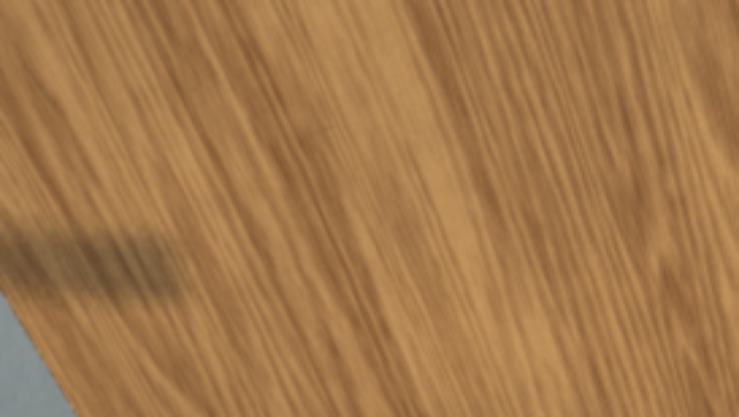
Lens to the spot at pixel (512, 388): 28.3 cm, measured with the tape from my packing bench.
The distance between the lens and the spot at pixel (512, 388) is 28.3 cm.
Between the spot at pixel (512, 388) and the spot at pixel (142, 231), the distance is 13.3 cm.
